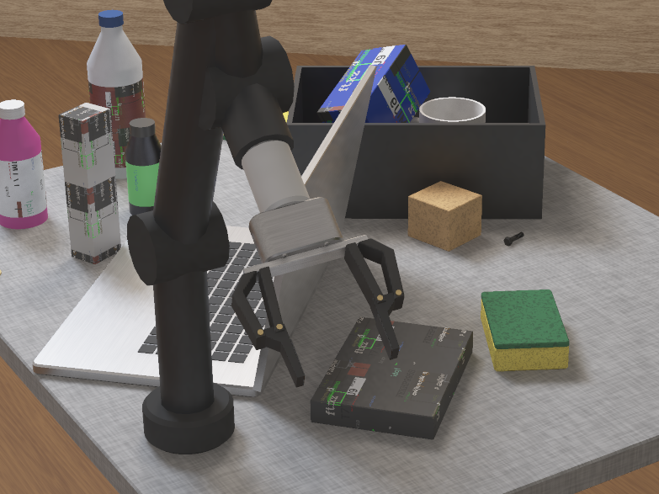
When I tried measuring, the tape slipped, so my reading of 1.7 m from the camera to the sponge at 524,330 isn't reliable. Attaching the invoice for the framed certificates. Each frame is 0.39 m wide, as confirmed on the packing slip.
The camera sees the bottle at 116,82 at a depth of 2.07 m.
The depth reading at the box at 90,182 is 1.87 m.
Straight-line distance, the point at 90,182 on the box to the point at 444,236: 0.4 m.
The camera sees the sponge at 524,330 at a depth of 1.69 m.
